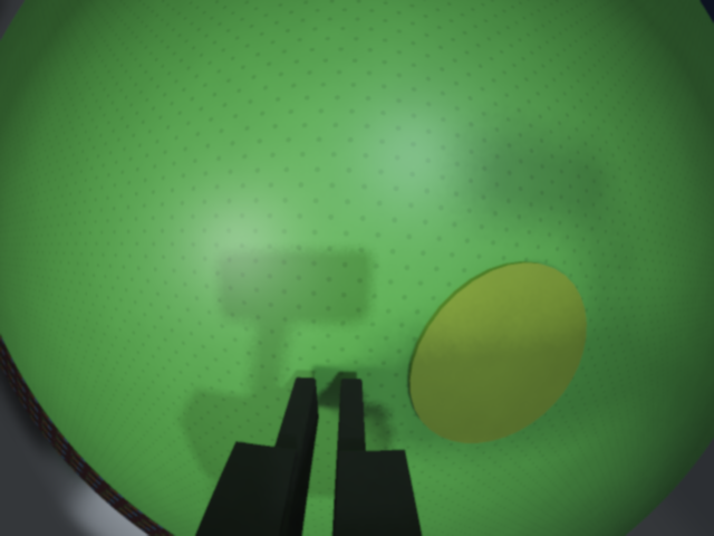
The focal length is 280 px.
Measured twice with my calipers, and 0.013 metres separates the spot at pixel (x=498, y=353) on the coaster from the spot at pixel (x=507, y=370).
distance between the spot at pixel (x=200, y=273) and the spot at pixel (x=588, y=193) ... 0.198 metres
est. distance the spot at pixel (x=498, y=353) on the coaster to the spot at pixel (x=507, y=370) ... 0.013 metres
